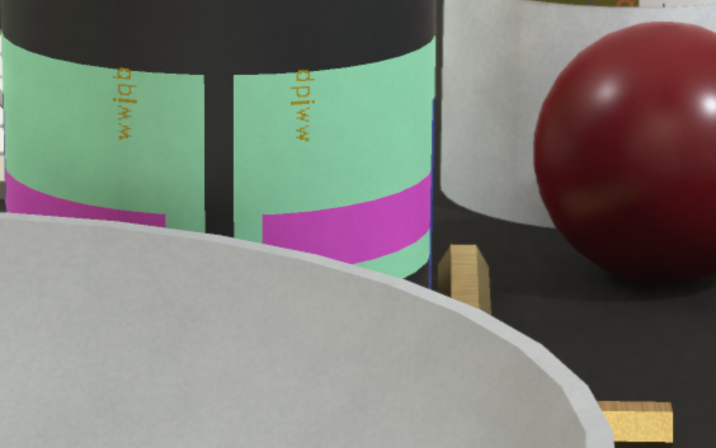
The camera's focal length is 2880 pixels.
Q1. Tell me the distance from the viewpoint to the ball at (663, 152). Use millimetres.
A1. About 449 mm

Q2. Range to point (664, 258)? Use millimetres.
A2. About 457 mm

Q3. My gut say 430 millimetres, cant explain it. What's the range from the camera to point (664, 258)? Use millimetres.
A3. About 457 mm

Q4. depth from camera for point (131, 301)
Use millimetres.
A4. About 378 mm

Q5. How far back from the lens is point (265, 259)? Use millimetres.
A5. About 372 mm

